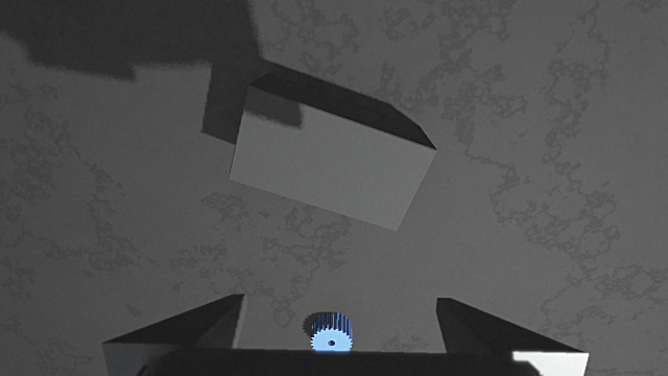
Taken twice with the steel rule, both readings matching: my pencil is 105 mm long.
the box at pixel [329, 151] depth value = 221 mm
